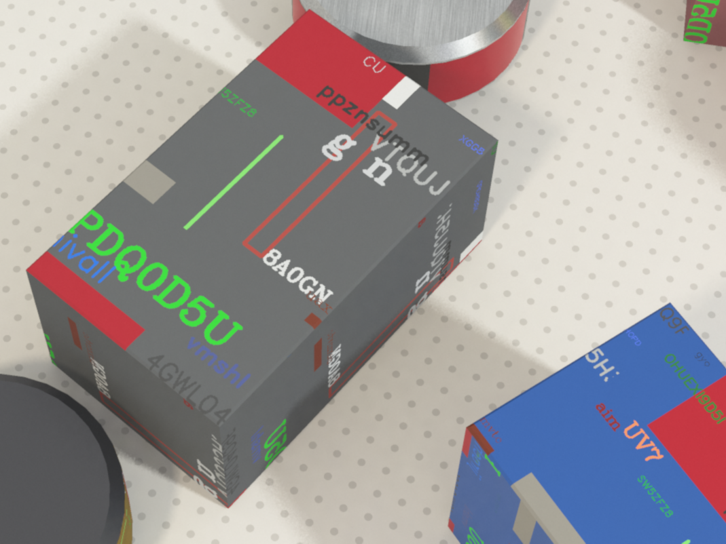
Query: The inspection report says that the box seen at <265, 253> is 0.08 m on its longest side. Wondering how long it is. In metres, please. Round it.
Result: 0.08 m
